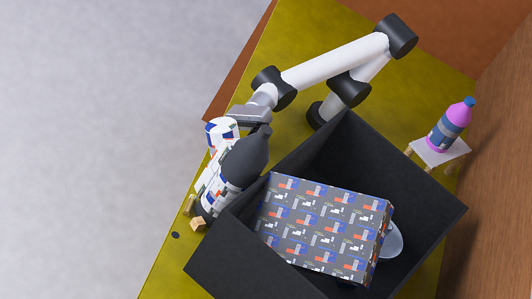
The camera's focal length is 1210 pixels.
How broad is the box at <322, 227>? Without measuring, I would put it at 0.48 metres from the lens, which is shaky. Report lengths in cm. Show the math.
Depth ≈ 268.3 cm
Edge pixels: (306, 272), (331, 186)
Span in the image = sqrt((331 - 306)^2 + (272 - 186)^2) = 90 px
Real span = depth * span in the image / focal length = 268.3 * 90 / 1210 = 20.0 cm
